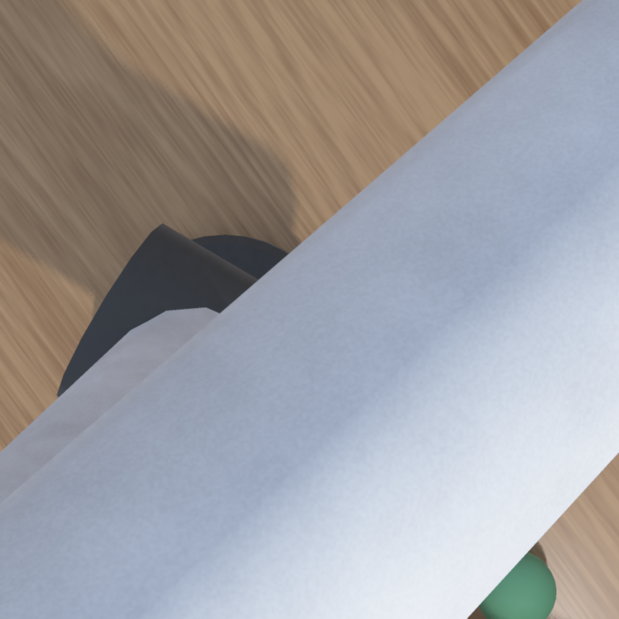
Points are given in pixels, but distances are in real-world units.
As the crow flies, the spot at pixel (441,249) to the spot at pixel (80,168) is 53.7 centimetres.
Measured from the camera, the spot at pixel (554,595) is 73.5 centimetres away.
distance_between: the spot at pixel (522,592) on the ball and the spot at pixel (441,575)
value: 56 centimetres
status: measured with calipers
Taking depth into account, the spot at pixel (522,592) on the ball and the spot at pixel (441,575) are 56 centimetres apart.
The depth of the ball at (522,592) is 79.5 centimetres.
